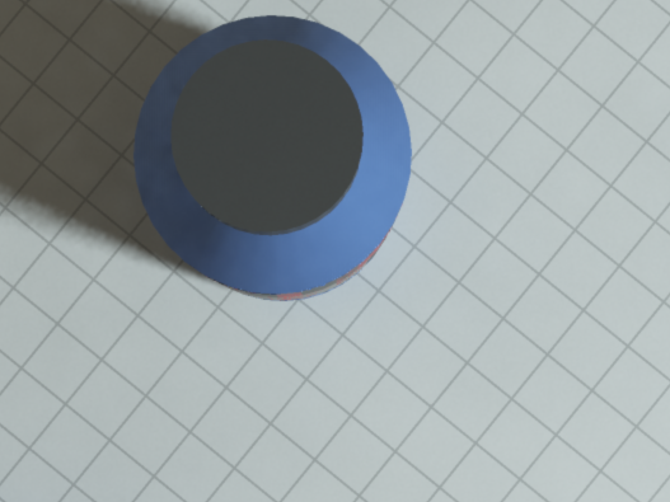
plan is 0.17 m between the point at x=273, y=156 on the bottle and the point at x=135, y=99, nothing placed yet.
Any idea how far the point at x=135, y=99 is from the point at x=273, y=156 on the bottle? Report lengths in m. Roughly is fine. 0.13
